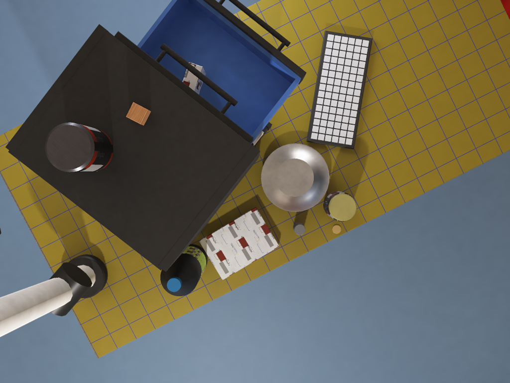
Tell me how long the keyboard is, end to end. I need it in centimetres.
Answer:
30 cm
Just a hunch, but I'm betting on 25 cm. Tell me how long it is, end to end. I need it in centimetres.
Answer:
30 cm
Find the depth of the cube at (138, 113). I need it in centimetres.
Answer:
84 cm
